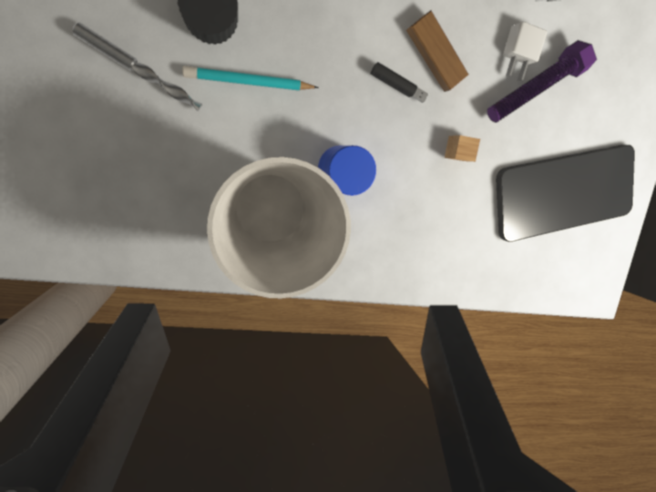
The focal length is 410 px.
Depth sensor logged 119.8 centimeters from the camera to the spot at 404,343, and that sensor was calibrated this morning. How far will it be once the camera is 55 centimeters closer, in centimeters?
Going by the figure you gave, it's 64.8 centimeters.
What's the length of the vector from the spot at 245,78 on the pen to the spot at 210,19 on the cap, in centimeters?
4.9 centimeters
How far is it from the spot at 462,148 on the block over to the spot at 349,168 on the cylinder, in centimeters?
It comes to 11.9 centimeters.
